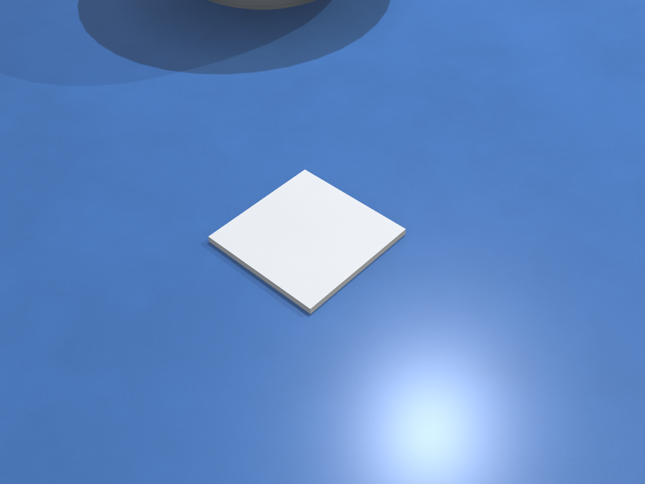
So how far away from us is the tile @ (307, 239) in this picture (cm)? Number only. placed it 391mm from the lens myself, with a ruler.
39.1
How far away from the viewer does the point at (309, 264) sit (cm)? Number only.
37.8
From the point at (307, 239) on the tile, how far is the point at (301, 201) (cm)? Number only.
2.9
